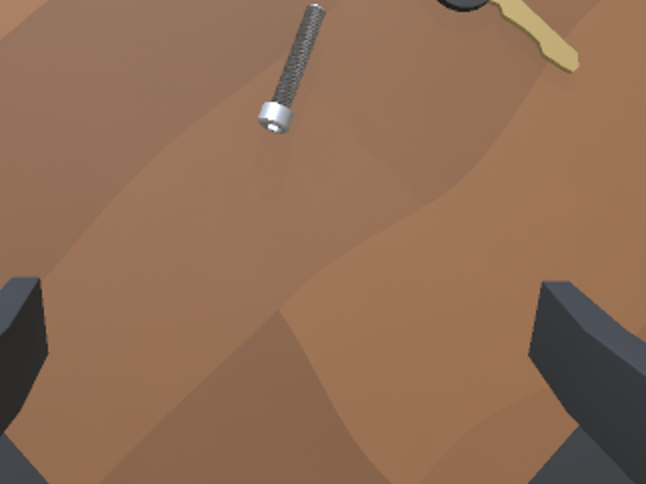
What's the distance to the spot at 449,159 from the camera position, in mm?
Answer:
Depth: 194 millimeters.
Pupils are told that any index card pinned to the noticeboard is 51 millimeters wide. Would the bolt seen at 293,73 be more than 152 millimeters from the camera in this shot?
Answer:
yes
